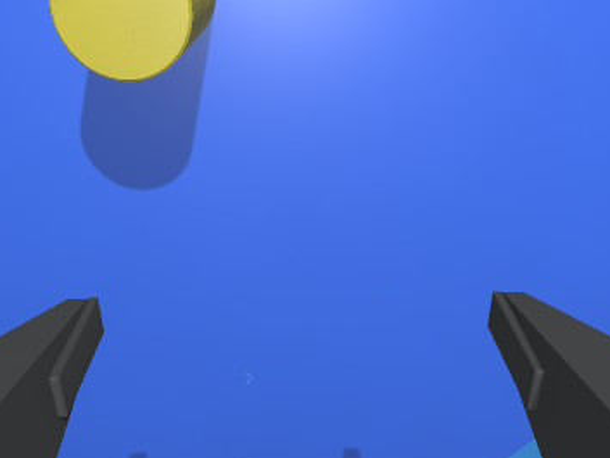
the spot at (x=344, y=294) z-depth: 28 centimetres.
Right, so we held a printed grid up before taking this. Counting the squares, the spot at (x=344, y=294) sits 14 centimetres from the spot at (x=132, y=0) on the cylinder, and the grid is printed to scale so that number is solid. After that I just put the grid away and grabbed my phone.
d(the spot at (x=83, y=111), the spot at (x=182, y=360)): 11 centimetres.
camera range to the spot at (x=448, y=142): 23 centimetres.
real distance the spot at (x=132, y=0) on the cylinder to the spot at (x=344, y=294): 14 centimetres.
